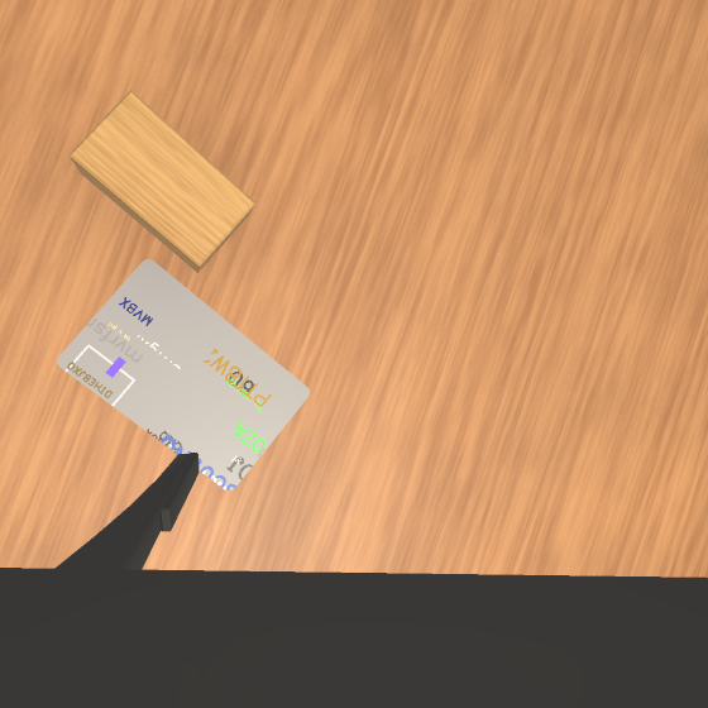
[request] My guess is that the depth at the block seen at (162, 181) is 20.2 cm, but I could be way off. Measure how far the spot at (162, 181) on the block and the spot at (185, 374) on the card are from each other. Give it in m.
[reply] 0.076 metres.
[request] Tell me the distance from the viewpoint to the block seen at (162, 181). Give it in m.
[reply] 0.225 metres.
